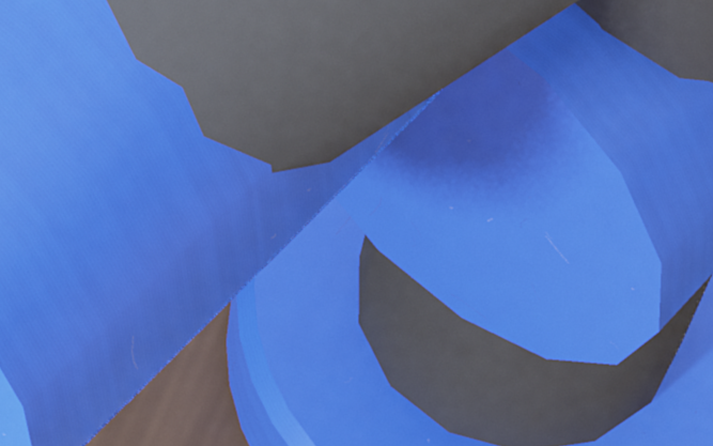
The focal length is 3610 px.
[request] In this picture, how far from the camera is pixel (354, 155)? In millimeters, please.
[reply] About 624 millimetres.
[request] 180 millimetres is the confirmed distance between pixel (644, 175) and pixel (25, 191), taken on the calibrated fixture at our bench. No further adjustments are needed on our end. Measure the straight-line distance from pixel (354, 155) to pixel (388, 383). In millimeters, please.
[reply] Straight line: 269 millimetres.
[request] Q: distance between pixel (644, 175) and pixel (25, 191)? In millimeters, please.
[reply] You said it's 180 millimetres.
